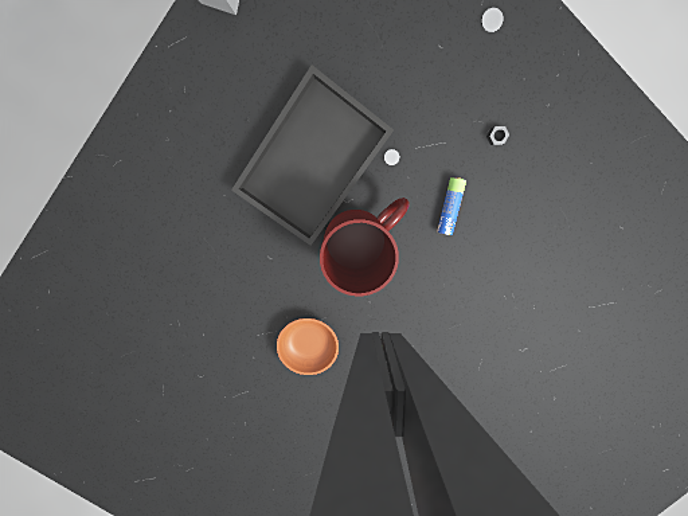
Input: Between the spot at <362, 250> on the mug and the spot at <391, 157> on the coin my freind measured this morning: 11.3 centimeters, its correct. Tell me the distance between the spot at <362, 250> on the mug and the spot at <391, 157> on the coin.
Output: 11.3 centimeters
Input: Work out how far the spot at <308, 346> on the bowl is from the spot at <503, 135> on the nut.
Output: Straight line: 34.3 centimeters.
